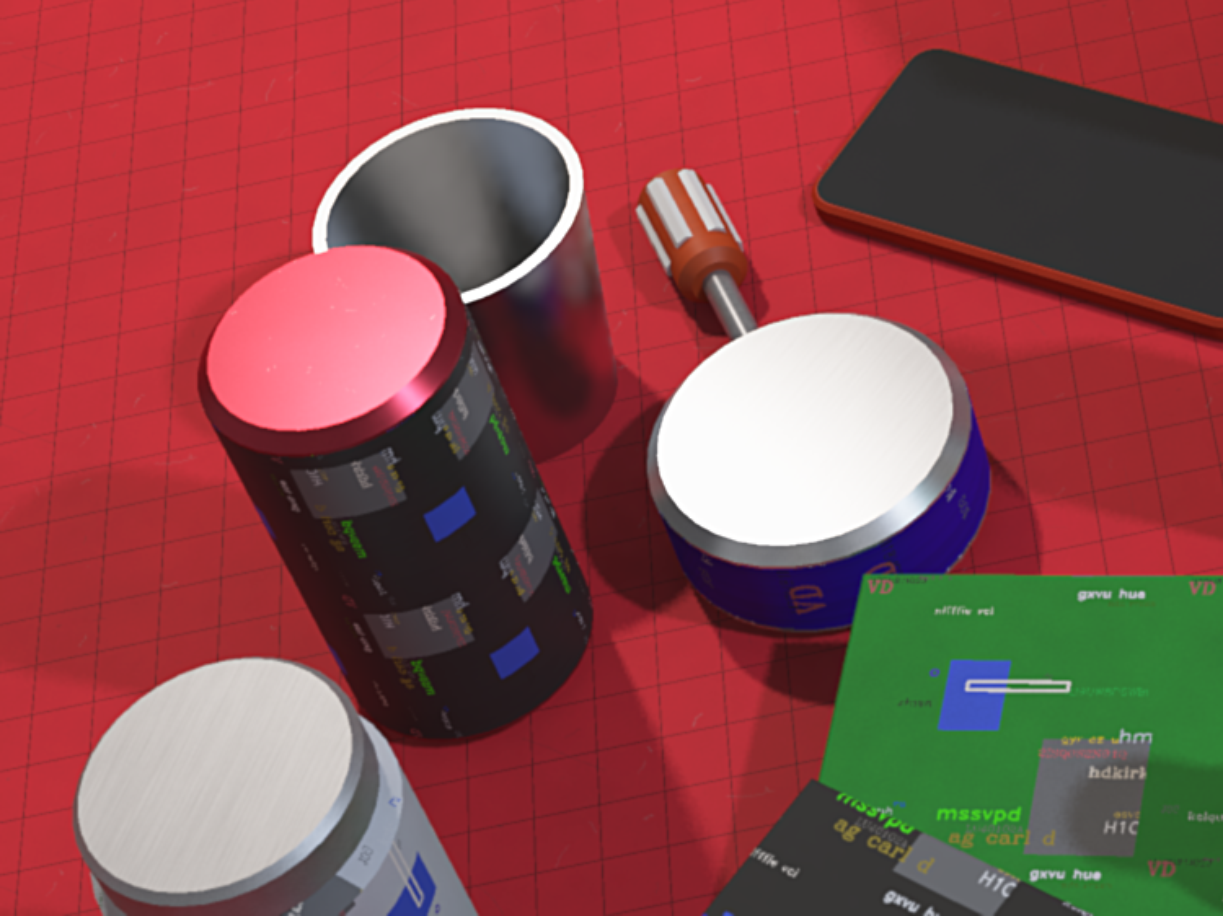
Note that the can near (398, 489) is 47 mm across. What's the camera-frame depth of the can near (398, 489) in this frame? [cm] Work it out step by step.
Physical span ≈ 4.7 cm (from the question)
Edges: (281, 553), (521, 433)
Span in the image = sqrt((521 - 281)^2 + (553 - 433)^2) = 268 px
Focal length ≈ 3780 px
Depth = focal length * physical span / span in the image = 3780 * 4.7 / 268 = 66.3 cm
